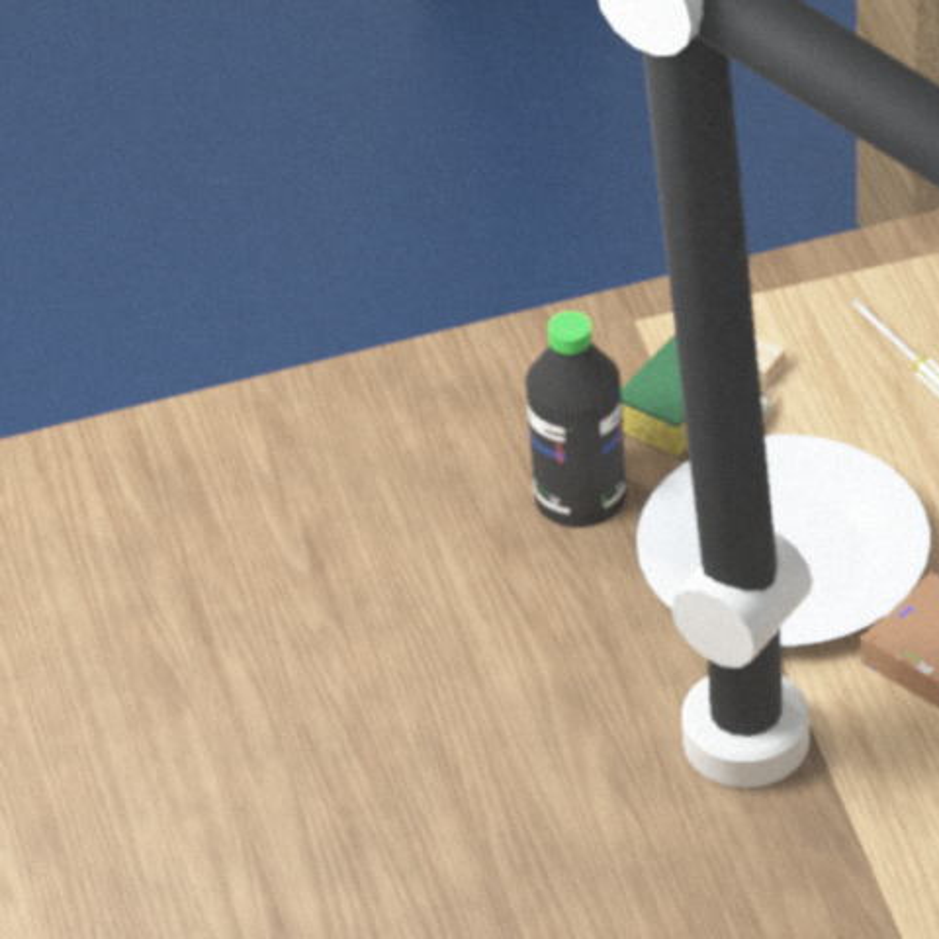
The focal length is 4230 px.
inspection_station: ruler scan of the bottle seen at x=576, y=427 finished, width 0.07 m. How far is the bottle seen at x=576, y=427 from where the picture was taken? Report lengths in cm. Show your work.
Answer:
Actual size = 7.0 cm (as stated)
Opposite edges: (530, 422), (621, 416)
Size in the image = √((621 − 530)² + (422 − 416)²) = 91 px
Distance = focal length × actual size ÷ size in the image = 4230 × 7.0 ÷ 91 = 325.4 cm
